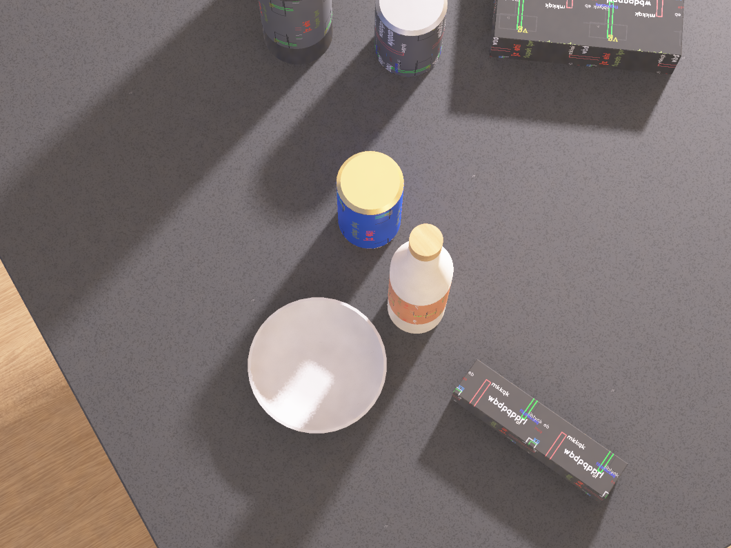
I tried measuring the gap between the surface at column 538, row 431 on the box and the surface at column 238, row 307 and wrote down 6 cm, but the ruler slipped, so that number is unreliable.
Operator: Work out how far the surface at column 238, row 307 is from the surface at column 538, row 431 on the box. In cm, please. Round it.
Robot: 33 cm
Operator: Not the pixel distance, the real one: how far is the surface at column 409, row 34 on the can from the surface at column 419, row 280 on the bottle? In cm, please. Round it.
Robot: 28 cm
